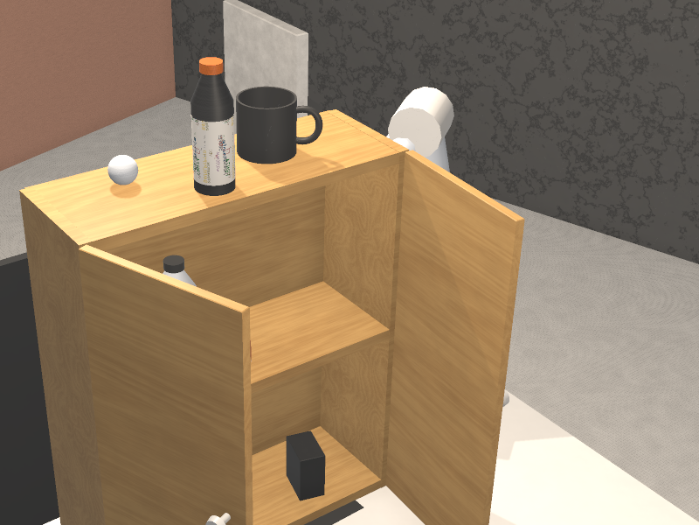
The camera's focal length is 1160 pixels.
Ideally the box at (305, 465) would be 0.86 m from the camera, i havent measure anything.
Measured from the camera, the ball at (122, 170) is 1.52 m away.
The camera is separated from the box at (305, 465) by 1.87 m.
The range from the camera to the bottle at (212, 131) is 1.48 m.
